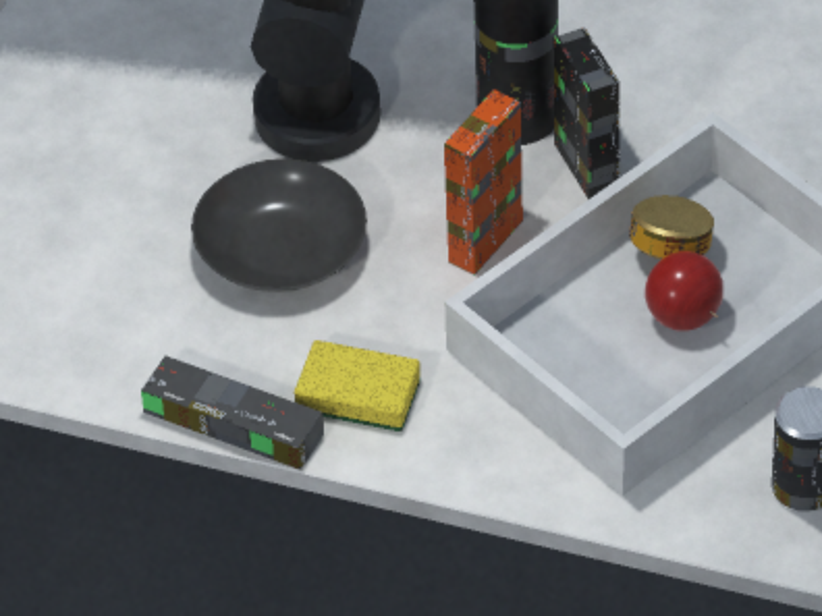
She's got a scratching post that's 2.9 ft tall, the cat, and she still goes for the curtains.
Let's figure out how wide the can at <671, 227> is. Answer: 0.3 ft
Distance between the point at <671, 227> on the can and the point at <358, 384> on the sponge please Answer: 1.2 ft
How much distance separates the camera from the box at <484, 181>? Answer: 13.7 ft
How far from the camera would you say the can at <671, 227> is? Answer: 13.8 ft
